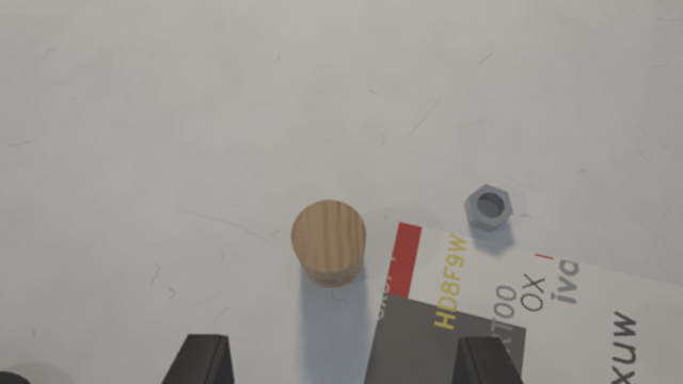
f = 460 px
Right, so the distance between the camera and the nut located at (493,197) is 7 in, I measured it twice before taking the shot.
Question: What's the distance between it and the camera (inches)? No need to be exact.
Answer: 7 in

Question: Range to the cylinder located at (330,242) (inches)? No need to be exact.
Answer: Around 6 in

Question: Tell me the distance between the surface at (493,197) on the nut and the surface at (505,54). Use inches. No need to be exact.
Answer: Around 3 in

